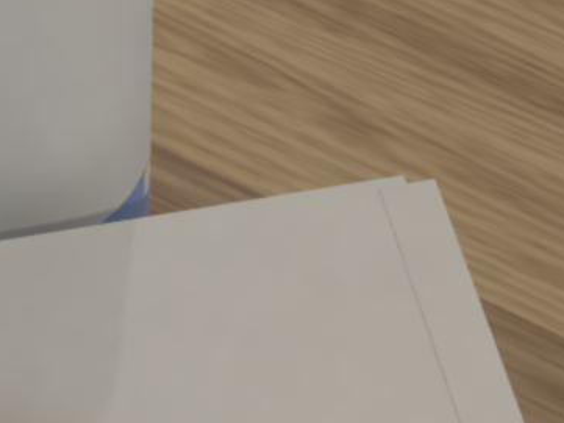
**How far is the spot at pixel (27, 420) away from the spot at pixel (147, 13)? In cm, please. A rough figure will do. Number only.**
12

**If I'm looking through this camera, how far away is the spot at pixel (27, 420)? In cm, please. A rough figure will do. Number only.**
76

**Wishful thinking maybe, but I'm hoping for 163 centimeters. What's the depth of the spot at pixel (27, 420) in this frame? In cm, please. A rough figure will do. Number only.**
76

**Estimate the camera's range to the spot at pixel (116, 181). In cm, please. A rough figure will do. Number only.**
83

